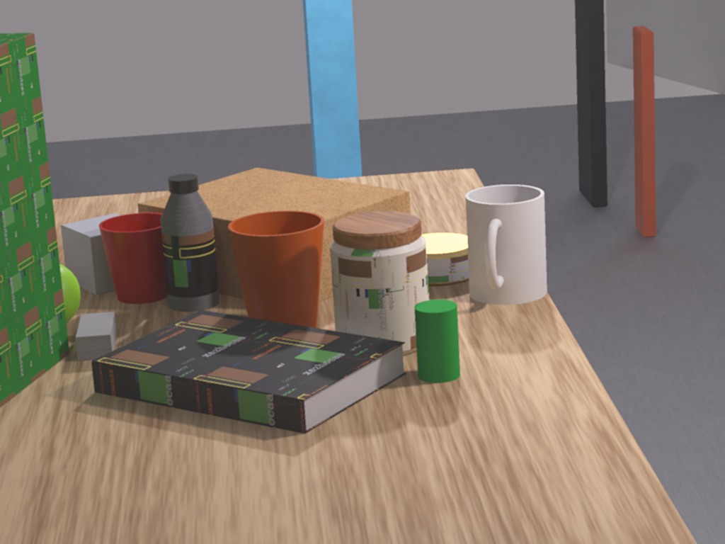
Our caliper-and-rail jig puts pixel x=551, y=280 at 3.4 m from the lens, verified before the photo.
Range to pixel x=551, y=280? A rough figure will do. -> 3.4 m
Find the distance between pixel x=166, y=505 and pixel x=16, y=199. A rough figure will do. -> 0.3 m
